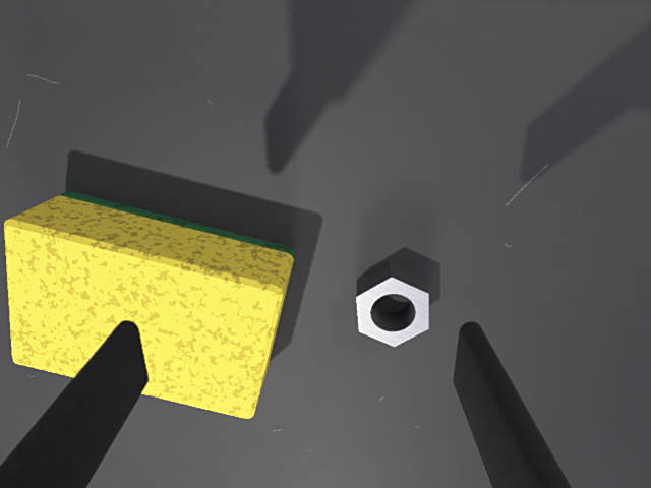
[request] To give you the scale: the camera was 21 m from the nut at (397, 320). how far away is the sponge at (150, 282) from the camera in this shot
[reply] It's roughly 17.3 centimetres from the lens.
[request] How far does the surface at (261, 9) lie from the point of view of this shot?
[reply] 16.8 centimetres or so.
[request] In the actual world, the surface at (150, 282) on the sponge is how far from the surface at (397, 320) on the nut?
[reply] Roughly 11.2 centimetres in a straight line.
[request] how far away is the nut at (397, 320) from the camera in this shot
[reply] It looks closer to 21 centimetres, so I'd double-check that 21 m.
